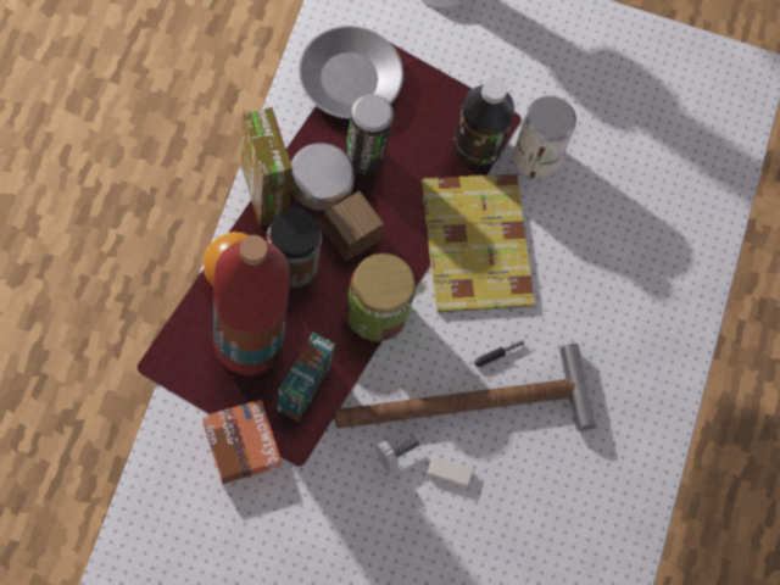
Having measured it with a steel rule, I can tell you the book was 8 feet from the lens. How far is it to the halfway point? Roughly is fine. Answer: 4 feet
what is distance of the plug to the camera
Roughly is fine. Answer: 8 feet
